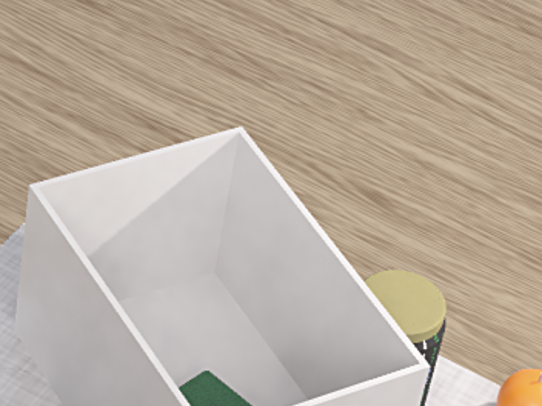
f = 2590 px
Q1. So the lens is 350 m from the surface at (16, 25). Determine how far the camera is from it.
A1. I think there's been a mix-up: it looks like 353 centimeters, not 350 m.

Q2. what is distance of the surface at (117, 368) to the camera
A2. Approximately 204 centimeters.

